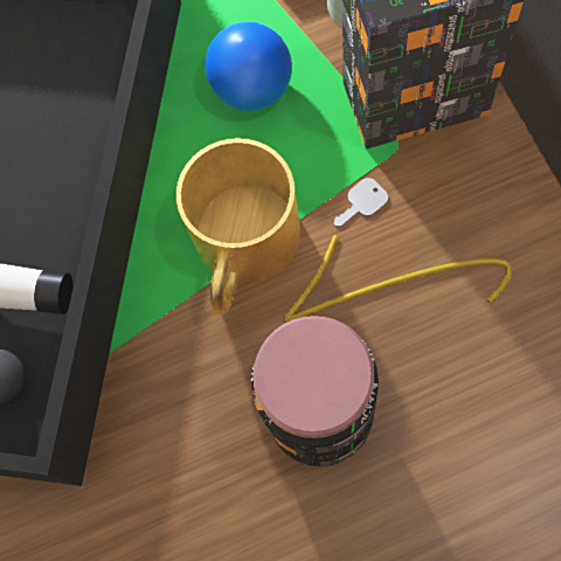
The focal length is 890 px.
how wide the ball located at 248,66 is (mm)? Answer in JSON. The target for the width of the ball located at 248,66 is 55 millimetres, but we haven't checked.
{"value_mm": 64}
